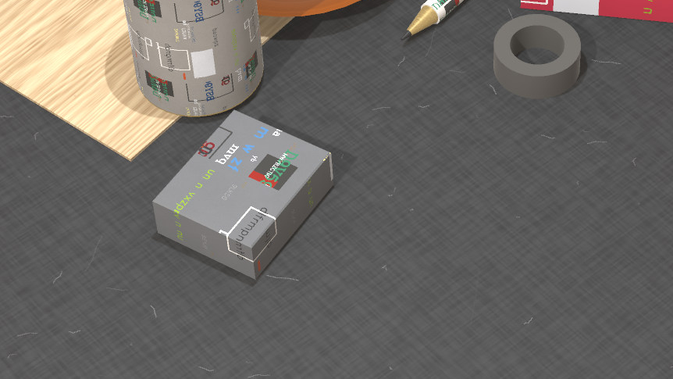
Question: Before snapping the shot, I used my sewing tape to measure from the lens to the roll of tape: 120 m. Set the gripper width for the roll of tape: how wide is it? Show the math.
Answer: 120 m can't be right, so I'll go by the picture.
Distance ≈ 120.7 cm
Edges: (493, 56), (579, 56)
Span in the image = 579 - 493 = 86 px
Focal length ≈ 2080 px
True span = distance × span in the image / focal length = 120.7 × 86 / 2080 = 5.0 cm
